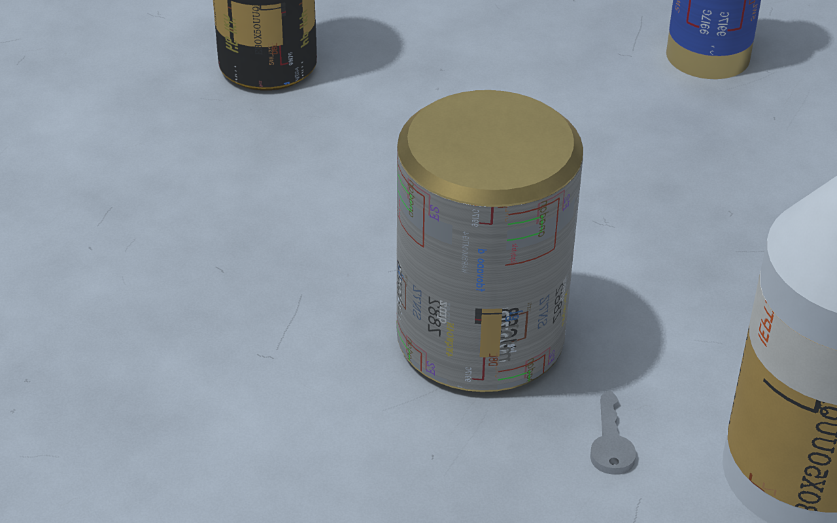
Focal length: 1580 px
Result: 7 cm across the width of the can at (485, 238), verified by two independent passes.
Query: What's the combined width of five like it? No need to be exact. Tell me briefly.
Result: That would be 35 cm.
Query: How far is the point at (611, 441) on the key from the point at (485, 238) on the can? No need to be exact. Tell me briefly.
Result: Straight line: 10 cm.
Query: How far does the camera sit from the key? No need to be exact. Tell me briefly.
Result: The depth is 63 cm.
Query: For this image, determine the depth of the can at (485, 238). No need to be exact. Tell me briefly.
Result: That's 60 cm.
